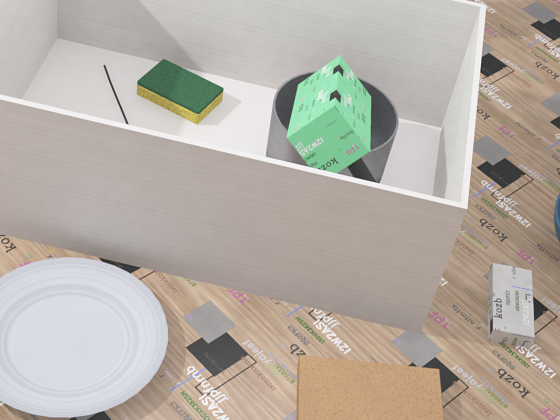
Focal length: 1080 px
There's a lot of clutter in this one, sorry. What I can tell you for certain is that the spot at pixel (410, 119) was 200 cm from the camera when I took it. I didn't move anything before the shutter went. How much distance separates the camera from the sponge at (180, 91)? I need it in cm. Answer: 192
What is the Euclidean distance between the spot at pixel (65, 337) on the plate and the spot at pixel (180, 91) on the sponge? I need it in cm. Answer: 55
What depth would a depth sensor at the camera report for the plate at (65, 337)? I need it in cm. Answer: 155
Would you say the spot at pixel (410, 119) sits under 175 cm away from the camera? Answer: Nope.
